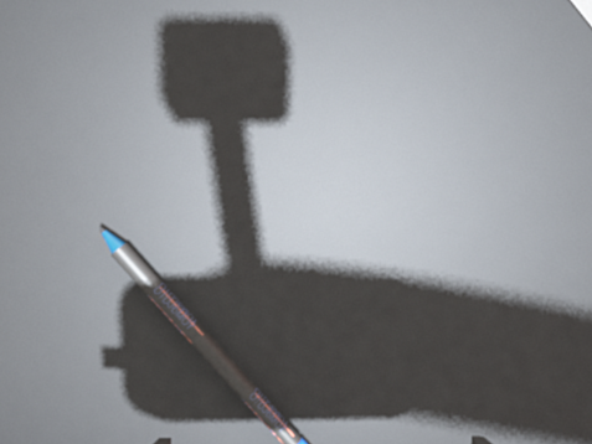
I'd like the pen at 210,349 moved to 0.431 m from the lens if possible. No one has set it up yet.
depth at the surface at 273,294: 0.216 m
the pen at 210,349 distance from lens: 0.211 m
